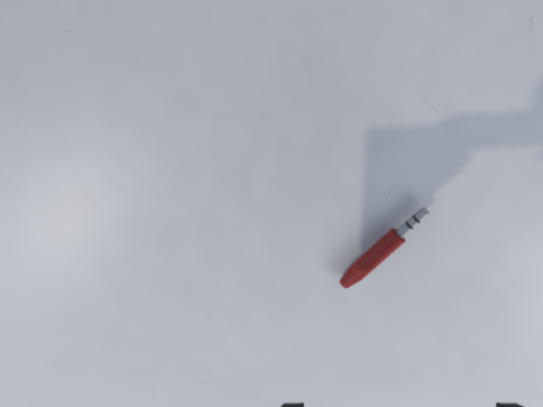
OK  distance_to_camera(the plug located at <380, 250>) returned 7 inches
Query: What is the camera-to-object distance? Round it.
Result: 7 inches
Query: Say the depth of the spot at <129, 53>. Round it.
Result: 6 inches
